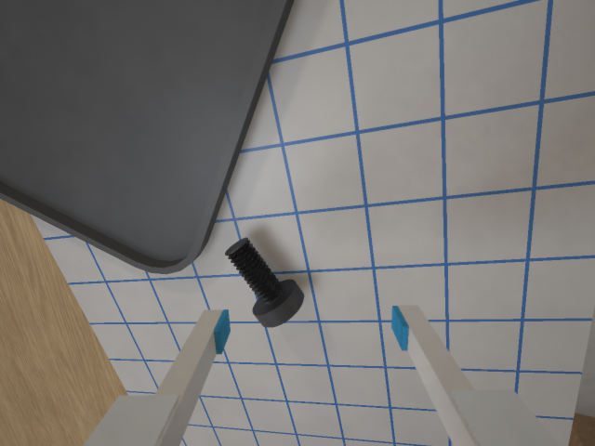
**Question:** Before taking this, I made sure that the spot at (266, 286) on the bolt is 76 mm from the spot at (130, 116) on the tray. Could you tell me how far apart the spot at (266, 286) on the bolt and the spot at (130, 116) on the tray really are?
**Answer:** The spot at (266, 286) on the bolt and the spot at (130, 116) on the tray are 76 mm apart.

